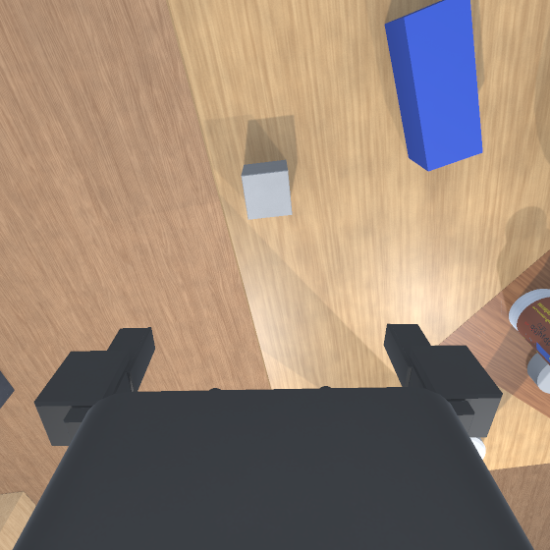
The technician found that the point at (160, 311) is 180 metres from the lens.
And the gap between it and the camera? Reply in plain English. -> It looks closer to 1.469 metres, so I'd double-check that 180 metres.
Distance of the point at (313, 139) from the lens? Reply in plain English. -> 0.308 metres, roughly.
